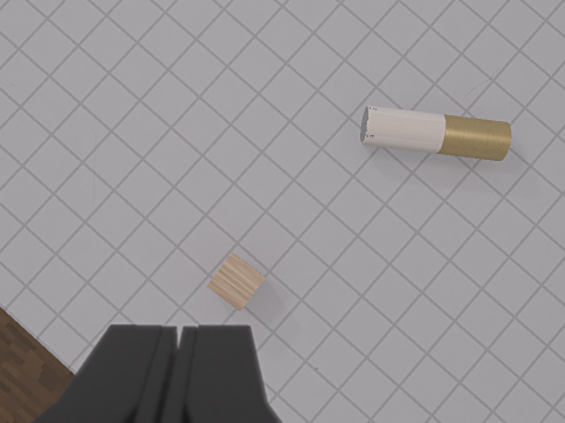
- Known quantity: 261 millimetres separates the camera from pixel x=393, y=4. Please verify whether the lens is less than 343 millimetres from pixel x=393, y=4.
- yes
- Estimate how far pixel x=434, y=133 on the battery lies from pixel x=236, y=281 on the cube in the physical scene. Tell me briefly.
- Straight line: 96 millimetres.
